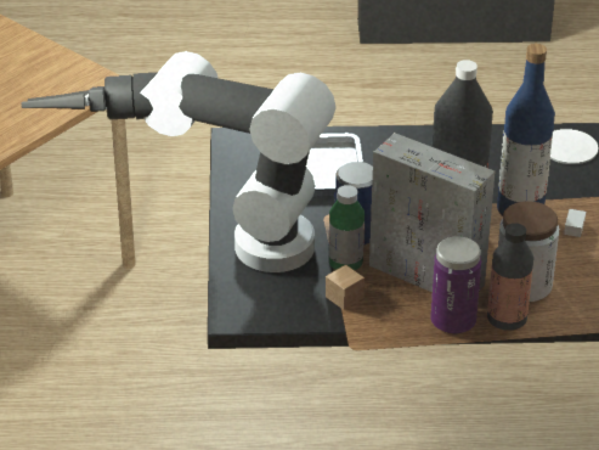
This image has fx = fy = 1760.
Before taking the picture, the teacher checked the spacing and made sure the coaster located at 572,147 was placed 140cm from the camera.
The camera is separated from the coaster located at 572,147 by 140cm.
